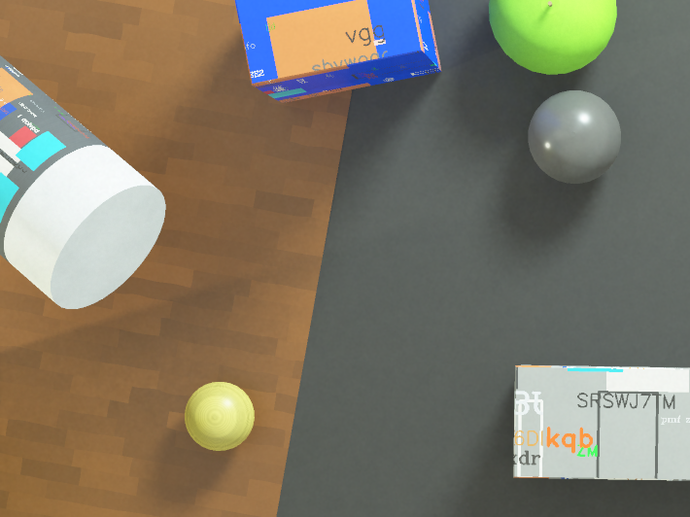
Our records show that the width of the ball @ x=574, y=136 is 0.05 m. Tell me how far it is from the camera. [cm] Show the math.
Physical size = 5.0 cm (as stated)
Edge pixels: (528, 137), (620, 137)
Size in the image = 620 - 528 = 92 px
Focal length: about 3720 px
Distance from the camera = focal length * physical size / size in the image = 3720 * 5.0 / 92 = 202.2 cm
